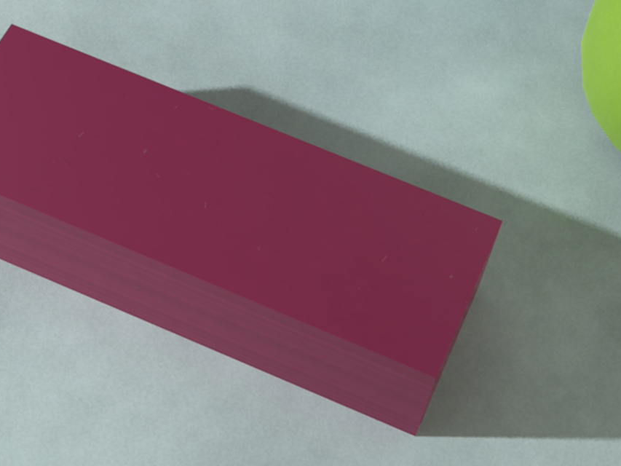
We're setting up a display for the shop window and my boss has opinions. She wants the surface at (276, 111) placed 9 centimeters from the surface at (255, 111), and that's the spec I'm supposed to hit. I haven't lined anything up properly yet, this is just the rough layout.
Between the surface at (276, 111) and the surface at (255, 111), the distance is 0.6 centimeters.
